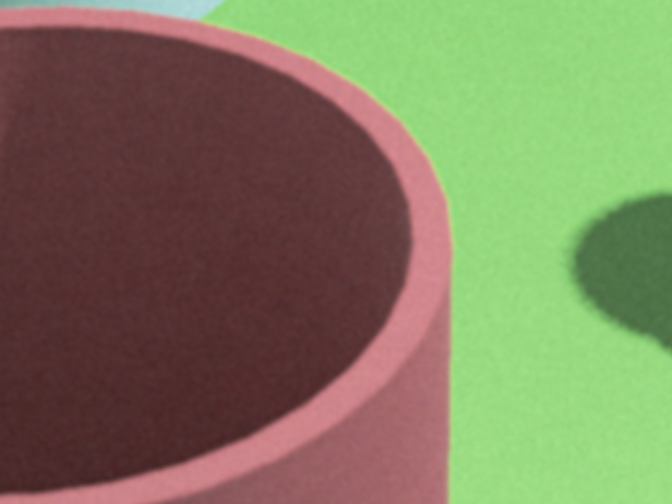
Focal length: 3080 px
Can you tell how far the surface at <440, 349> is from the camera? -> roughly 236 mm
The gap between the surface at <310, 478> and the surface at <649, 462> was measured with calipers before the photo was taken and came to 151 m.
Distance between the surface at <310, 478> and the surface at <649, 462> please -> About 151 mm, going by the photo. Is 151 m a typo?
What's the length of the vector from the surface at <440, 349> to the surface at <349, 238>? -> roughly 28 mm
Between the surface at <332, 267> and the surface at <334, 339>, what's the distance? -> roughly 8 mm
